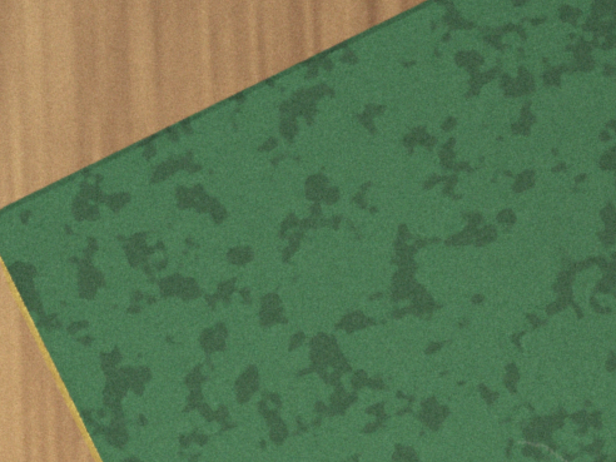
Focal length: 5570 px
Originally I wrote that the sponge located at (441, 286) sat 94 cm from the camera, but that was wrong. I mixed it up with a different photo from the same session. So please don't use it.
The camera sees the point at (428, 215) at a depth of 72 cm.
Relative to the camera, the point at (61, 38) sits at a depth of 77 cm.
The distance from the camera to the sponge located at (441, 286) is 72 cm.
